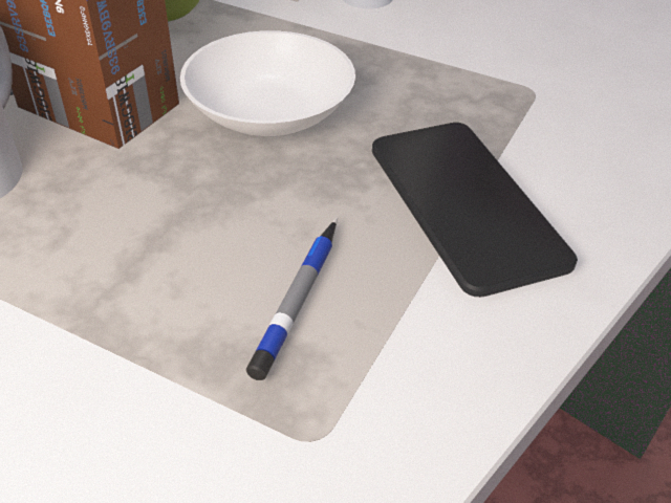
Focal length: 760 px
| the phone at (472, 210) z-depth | 46.8 cm. |
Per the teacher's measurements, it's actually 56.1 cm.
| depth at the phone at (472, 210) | 56.1 cm. |
